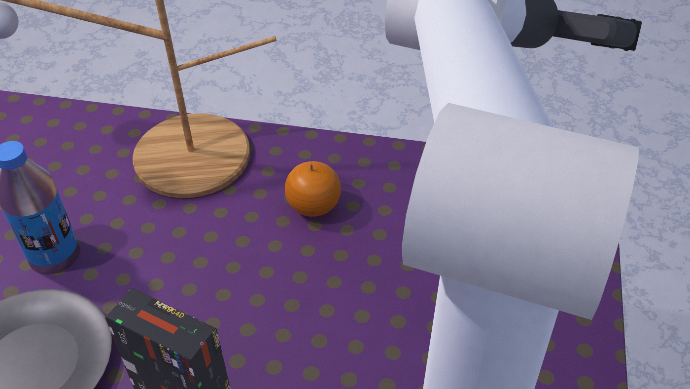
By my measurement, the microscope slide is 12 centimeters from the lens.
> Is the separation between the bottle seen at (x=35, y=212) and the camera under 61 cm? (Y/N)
N
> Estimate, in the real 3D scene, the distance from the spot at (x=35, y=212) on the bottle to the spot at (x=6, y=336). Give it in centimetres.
14 cm
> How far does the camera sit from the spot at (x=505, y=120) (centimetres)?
34.7 cm
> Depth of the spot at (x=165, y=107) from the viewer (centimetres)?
210.1 cm
